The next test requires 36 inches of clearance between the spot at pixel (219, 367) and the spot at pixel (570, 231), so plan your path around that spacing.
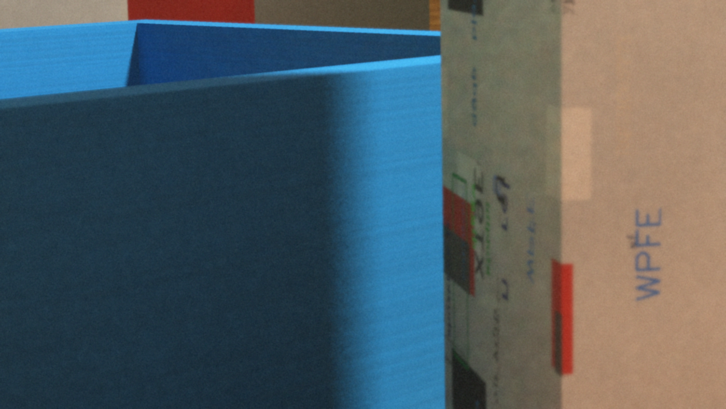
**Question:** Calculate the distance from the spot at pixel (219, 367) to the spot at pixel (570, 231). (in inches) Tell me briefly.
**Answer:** 4 inches

